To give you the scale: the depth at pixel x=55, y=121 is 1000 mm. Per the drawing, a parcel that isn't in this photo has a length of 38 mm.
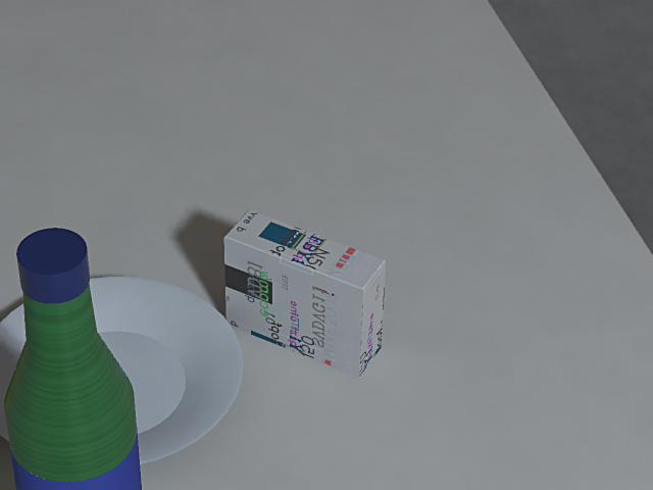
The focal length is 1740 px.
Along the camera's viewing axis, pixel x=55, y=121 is 1000 mm out.
